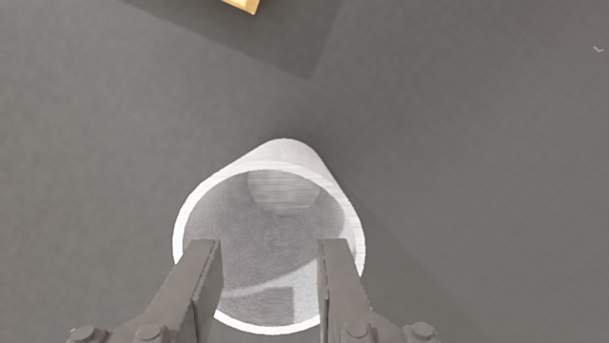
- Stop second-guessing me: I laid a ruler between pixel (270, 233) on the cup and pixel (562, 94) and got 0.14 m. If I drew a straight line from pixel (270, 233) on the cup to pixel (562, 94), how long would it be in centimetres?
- 14 cm
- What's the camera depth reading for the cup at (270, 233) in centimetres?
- 16.3 cm
